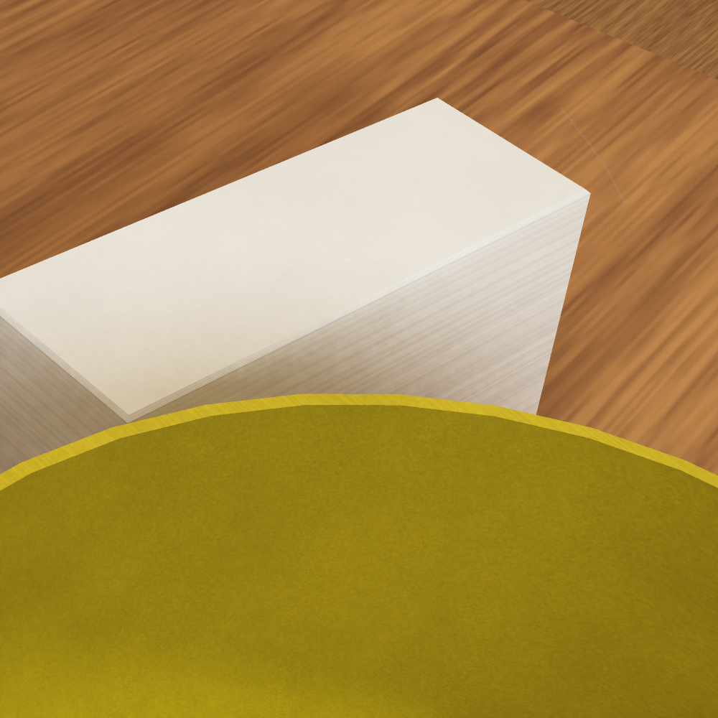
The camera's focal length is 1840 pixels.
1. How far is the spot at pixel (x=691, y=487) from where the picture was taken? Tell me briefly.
The z-distance from the camera to the spot at pixel (x=691, y=487) is 12.6 inches.
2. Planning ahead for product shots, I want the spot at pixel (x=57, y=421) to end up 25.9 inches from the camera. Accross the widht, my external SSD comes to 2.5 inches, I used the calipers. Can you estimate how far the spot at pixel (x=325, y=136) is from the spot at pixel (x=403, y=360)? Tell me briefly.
Between the spot at pixel (x=403, y=360) and the spot at pixel (x=325, y=136), the distance is 7.5 inches.
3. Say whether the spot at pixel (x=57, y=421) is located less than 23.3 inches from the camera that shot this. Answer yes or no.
yes
